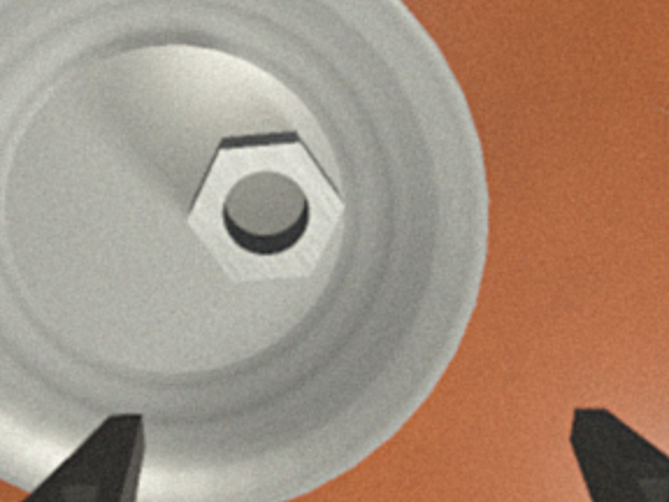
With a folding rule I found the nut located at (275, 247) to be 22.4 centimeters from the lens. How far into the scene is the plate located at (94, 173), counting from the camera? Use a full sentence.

The plate located at (94, 173) has a depth from the camera of 22.6 centimeters.

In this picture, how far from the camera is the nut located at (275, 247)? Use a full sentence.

In camera coordinates, the nut located at (275, 247) has a depth of 22.4 centimeters.

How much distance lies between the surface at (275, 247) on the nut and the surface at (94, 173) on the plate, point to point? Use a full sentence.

The Euclidean distance from the surface at (275, 247) on the nut to the surface at (94, 173) on the plate measures 5.3 centimeters.

